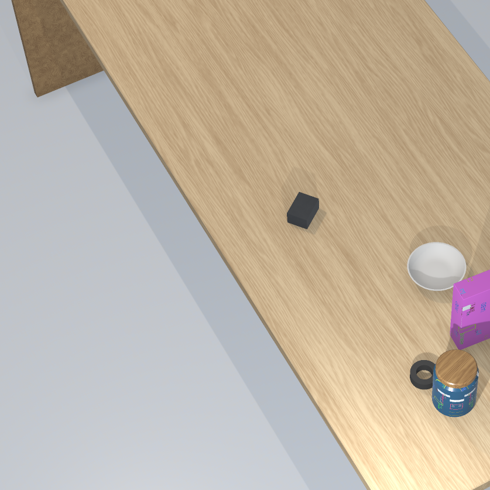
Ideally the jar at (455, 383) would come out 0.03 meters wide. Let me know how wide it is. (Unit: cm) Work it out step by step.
Distance from the camera ≈ 307.1 cm
Edge pixels: (432, 381), (477, 384)
Apparent size = √((477 - 432)² + (384 - 381)²) = 45 px
Focal length ≈ 1660 px
Real size = distance from the camera · apparent size / focal length = 307.1 · 45 / 1660 = 8.3 cm
